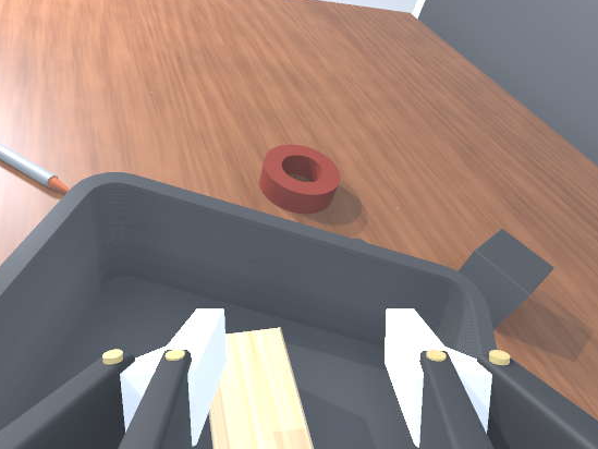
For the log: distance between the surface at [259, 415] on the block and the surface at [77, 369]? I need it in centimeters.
9.5 centimetres
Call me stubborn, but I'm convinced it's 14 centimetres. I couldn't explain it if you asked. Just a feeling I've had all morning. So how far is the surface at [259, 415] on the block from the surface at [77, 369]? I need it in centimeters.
9.5 centimetres
